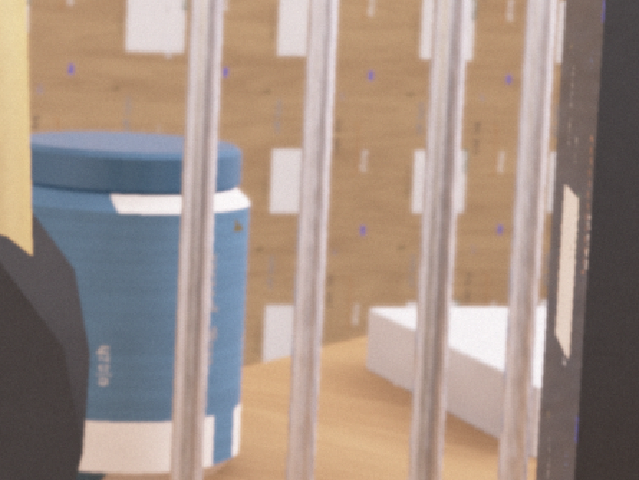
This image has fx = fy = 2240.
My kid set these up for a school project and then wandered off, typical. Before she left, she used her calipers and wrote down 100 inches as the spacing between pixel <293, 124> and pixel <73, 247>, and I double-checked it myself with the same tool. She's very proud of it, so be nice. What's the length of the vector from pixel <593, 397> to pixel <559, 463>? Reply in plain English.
The segment joining pixel <593, 397> and pixel <559, 463> has a length of 1 inch.

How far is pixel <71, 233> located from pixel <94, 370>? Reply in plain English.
Between pixel <71, 233> and pixel <94, 370>, the distance is 1.6 inches.

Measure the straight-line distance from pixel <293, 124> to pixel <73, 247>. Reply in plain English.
The segment joining pixel <293, 124> and pixel <73, 247> has a length of 100 inches.

